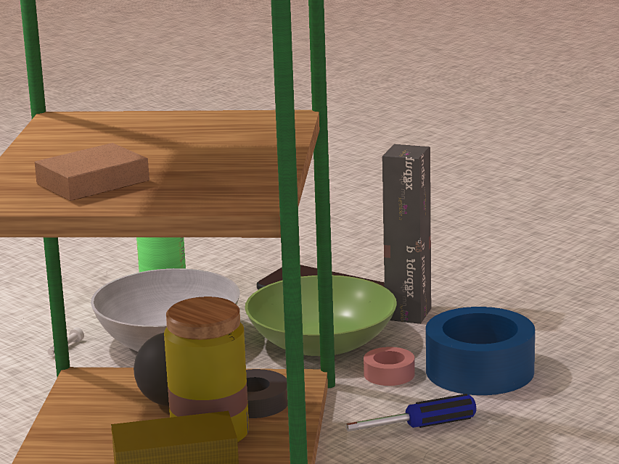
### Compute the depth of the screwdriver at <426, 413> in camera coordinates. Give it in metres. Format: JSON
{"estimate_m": 1.52}

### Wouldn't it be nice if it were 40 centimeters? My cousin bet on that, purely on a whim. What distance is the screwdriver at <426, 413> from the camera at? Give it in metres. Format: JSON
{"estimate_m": 1.52}

